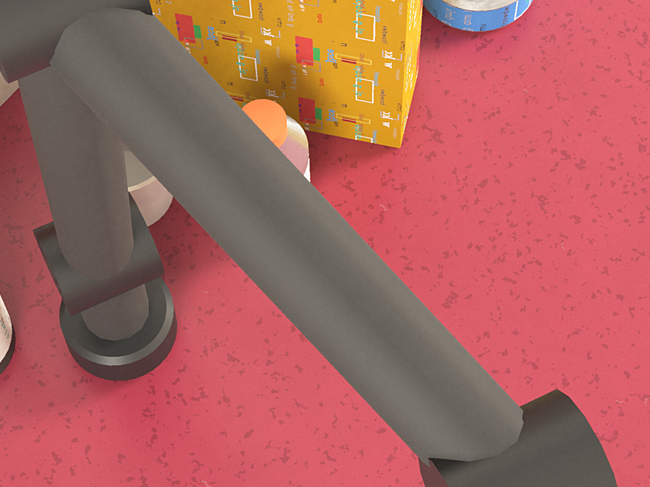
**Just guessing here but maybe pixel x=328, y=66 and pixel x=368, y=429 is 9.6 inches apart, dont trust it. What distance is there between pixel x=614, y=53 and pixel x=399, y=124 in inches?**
6.6 inches.

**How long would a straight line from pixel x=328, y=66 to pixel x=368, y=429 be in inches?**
9 inches.

